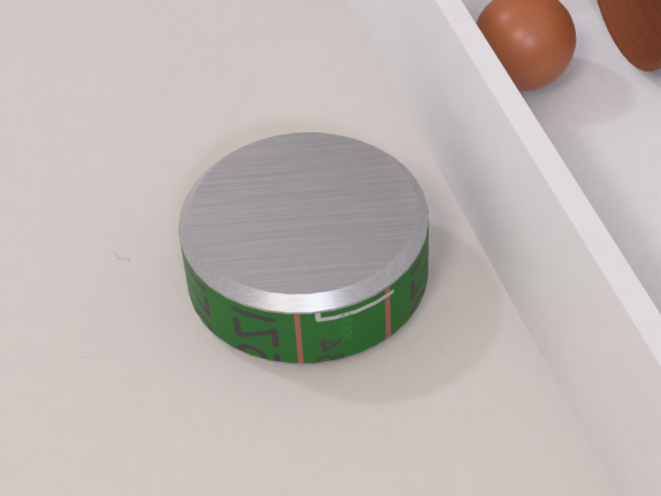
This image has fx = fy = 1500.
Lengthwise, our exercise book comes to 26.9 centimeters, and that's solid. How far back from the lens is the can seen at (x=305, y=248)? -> approx. 49.3 centimeters
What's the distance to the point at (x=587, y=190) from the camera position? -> approx. 55.1 centimeters
